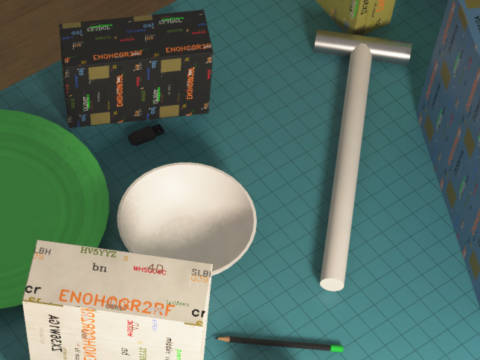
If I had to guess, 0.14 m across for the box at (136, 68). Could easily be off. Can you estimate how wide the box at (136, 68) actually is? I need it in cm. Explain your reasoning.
Depth ≈ 143.7 cm
Opposite edges: (63, 76), (212, 61)
Size in pixels = √((212 − 63)² + (76 − 61)²) = 150 px
Focal length ≈ 1340 px
Physical size = depth × size in pixels ÷ focal length = 143.7 × 150 ÷ 1340 = 16.1 cm
